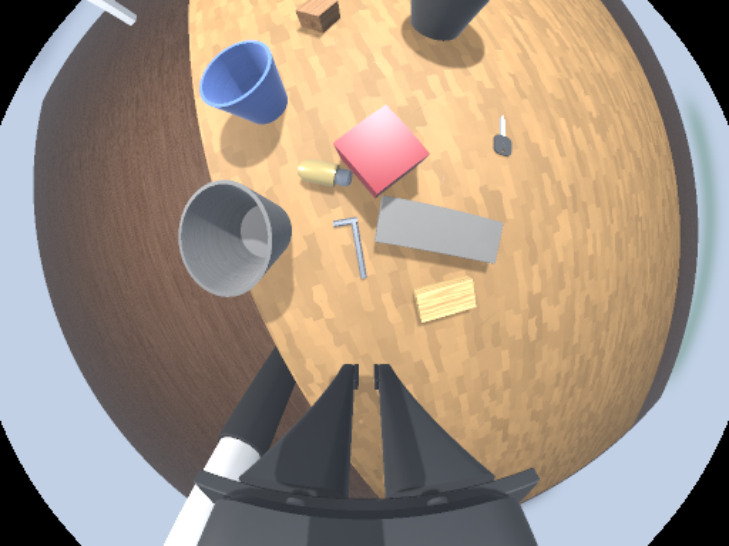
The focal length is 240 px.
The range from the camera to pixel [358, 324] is 257 millimetres.
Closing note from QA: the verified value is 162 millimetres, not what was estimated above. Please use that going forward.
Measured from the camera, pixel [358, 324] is 162 millimetres away.
